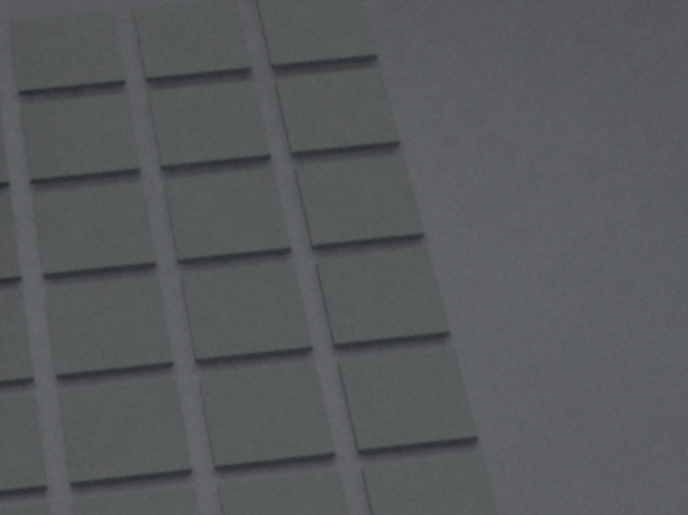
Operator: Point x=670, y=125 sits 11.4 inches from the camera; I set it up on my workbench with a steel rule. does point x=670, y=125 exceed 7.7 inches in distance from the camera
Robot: Yes.
